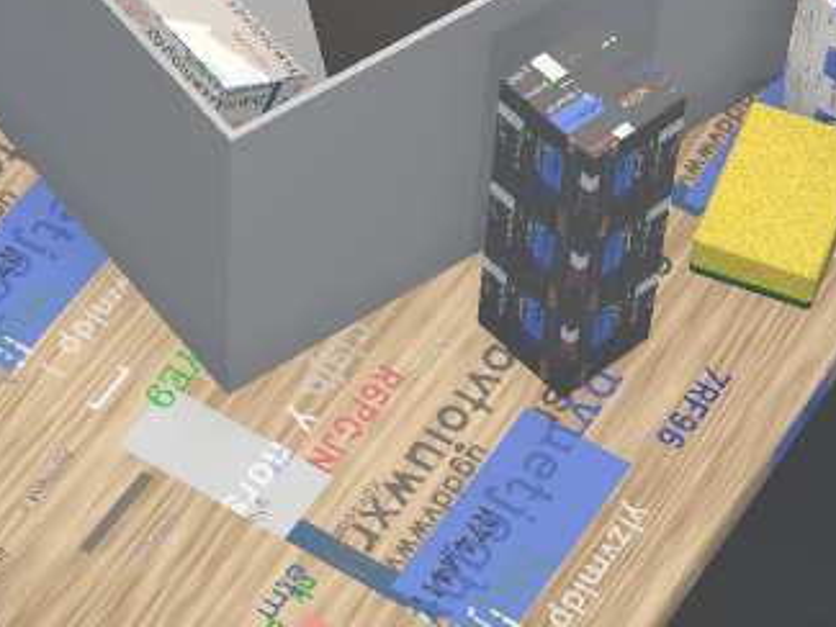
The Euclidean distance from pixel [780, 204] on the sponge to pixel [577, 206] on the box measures 0.7 ft.
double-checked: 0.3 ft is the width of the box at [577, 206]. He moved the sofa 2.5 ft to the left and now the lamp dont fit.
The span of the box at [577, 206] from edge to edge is 0.3 ft.
